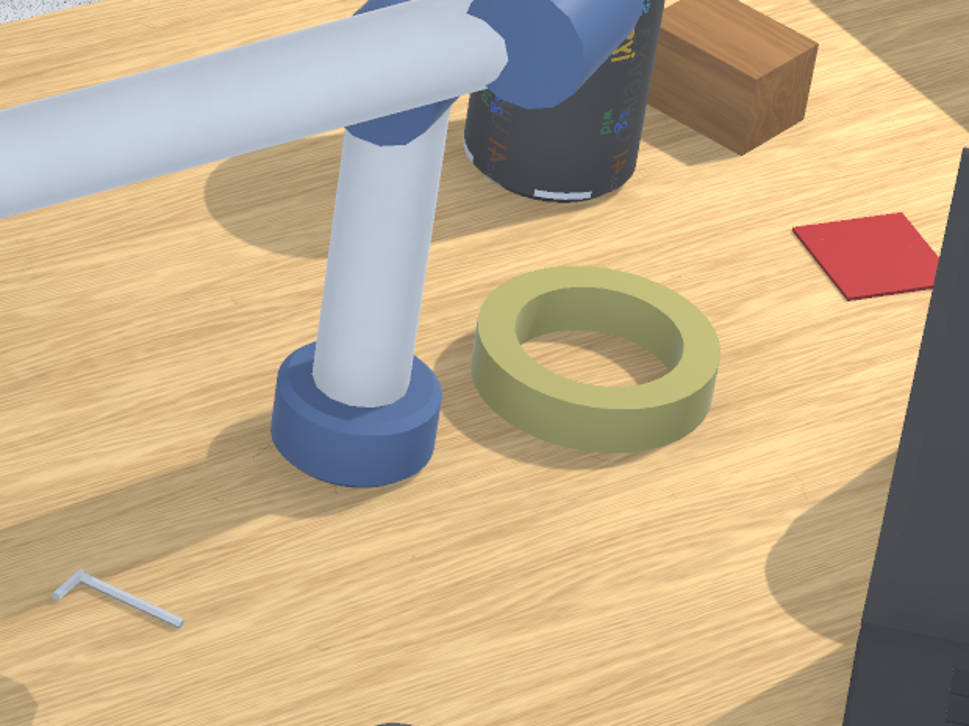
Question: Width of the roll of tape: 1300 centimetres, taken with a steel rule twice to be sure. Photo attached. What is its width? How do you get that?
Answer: 1300 centimetres can't be right, so I'll go by the picture.
Distance from the camera ≈ 220.1 cm
Edges: (476, 336), (715, 382)
Apparent span = √((715 − 476)² + (382 − 336)²) = 243 px
Focal length ≈ 4980 px
Real span = distance from the camera × apparent span ÷ focal length = 220.1 × 243 ÷ 4980 = 10.7 cm
